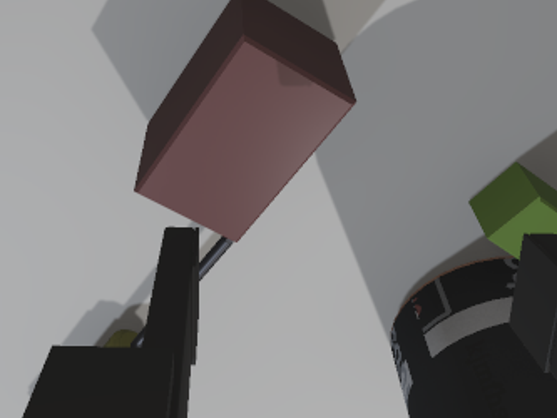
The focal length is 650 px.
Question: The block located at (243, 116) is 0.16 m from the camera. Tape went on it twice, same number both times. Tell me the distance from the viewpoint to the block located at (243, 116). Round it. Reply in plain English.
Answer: Measured from the camera, the block located at (243, 116) is 0.16 m away.

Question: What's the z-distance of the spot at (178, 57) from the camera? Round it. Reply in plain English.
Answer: Measured from the camera, the spot at (178, 57) is 0.19 m away.

